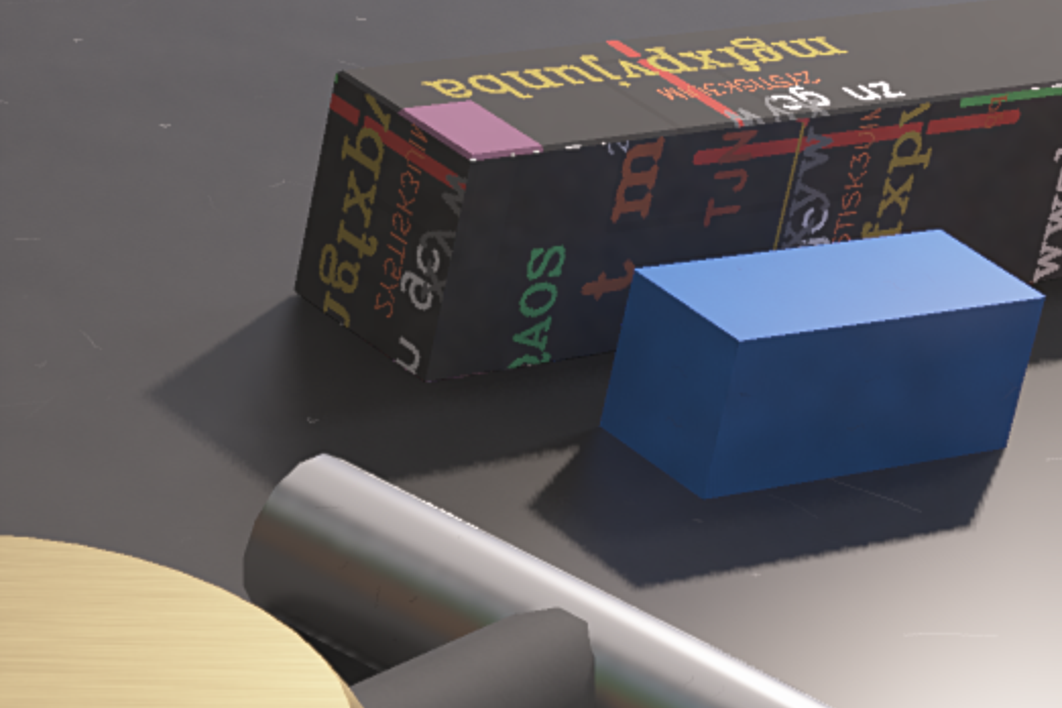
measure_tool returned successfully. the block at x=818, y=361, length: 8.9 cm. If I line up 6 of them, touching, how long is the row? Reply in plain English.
It works out to 53.4 cm.
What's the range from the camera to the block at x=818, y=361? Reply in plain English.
Depth: 102.4 cm.
